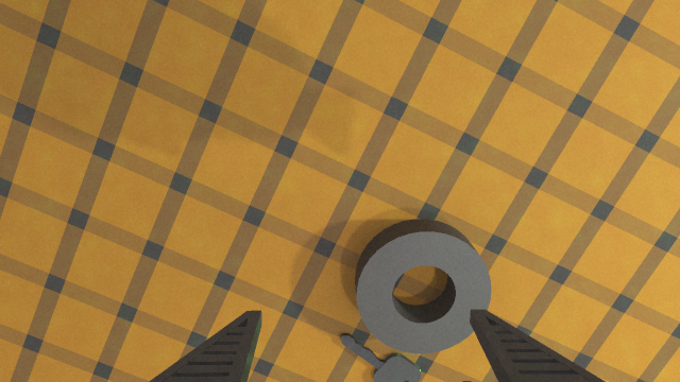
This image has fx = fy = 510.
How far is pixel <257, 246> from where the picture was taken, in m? Roughly 0.268 meters.
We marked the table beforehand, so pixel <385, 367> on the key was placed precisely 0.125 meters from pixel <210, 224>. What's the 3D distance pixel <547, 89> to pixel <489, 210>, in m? Roughly 0.066 meters.
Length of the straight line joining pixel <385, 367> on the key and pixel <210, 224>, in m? 0.125 meters.
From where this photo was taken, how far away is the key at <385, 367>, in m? Roughly 0.286 meters.
